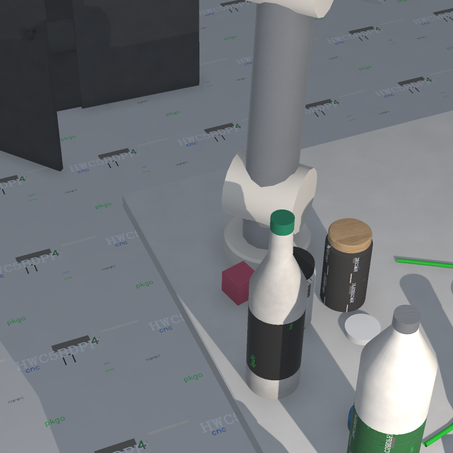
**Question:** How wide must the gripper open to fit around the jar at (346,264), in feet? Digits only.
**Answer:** 0.2

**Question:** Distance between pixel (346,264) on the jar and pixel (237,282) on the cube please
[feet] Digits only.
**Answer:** 0.6

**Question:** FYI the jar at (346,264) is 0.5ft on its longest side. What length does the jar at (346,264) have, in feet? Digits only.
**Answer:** 0.5

